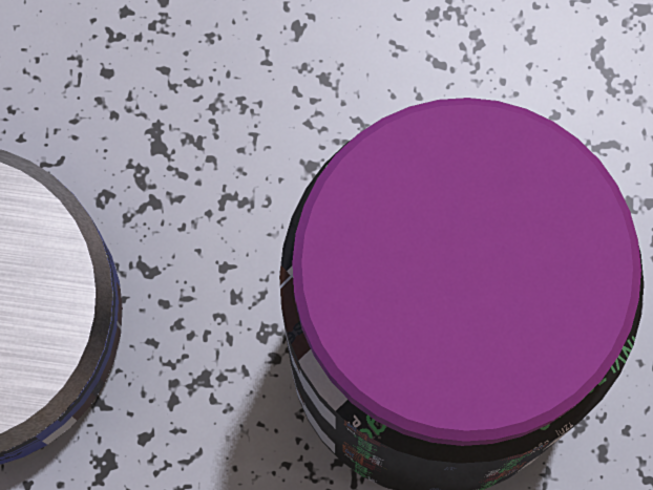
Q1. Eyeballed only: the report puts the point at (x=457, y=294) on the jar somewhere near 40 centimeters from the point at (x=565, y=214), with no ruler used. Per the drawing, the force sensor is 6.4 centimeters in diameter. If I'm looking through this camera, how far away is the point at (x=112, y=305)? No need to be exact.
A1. approx. 56 centimeters

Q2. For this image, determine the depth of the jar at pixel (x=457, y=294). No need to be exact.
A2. approx. 44 centimeters

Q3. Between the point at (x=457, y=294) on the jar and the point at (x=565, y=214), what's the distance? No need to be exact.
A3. approx. 3 centimeters

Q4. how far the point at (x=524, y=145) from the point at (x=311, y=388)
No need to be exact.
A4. approx. 7 centimeters

